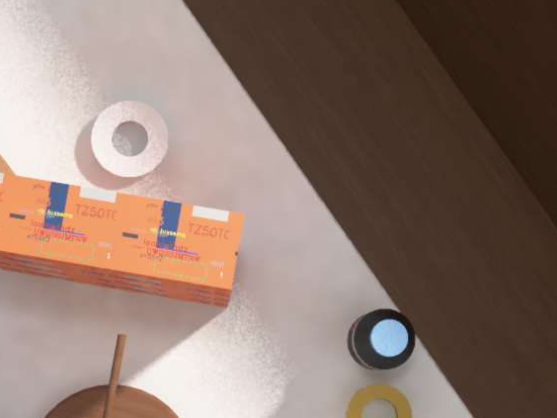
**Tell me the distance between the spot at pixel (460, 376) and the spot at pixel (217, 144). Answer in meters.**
0.89

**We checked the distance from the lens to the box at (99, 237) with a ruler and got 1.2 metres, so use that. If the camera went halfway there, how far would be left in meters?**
0.6

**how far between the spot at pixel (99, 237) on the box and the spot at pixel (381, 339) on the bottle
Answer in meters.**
0.28

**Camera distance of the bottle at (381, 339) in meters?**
1.37

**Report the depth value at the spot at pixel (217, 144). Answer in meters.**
1.5

